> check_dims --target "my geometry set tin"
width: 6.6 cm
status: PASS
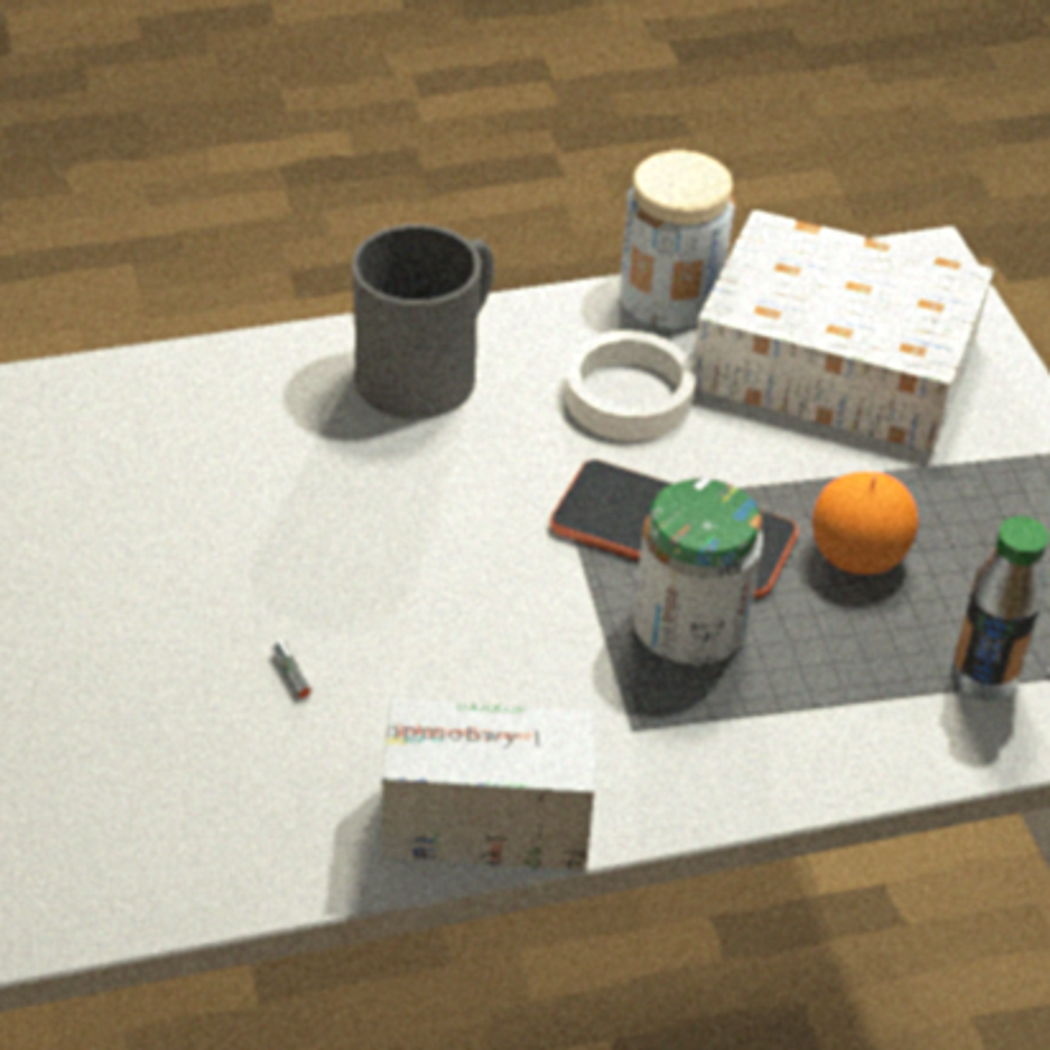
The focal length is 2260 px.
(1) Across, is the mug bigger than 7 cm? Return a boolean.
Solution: True
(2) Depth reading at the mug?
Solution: Roughly 158 cm
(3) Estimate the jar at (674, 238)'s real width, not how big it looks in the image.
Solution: Roughly 8 cm
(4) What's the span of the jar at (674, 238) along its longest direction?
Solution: Roughly 13 cm
